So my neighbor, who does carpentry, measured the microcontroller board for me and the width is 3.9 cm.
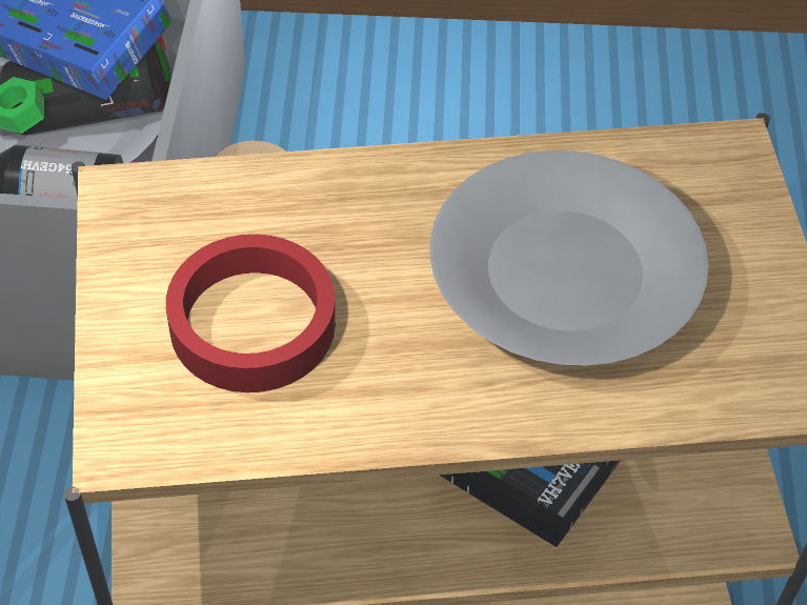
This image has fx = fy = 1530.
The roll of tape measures 9 cm across.
